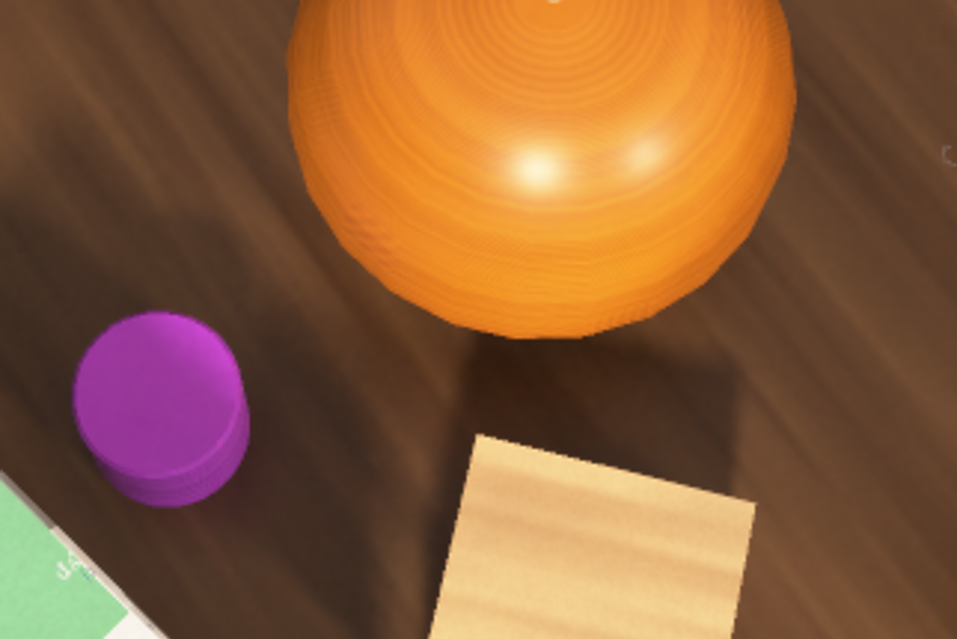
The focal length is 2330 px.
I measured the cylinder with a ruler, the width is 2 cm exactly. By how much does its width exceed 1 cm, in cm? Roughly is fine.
1 cm
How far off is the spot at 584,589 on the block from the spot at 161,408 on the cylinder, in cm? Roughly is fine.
5 cm
